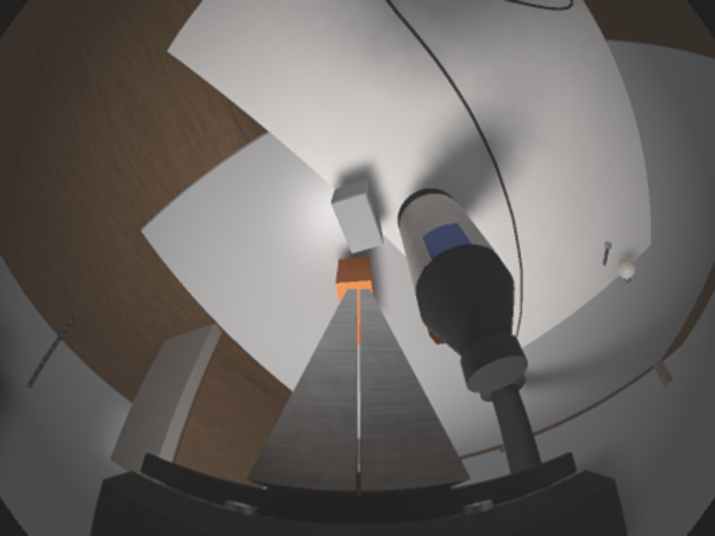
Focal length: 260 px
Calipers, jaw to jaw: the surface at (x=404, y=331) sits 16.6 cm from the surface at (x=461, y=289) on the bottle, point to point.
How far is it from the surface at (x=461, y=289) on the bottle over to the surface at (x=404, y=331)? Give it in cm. 16.6 cm
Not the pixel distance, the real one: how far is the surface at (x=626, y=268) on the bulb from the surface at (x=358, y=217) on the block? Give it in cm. 29.4 cm
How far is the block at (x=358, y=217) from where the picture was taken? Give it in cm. 15.2 cm
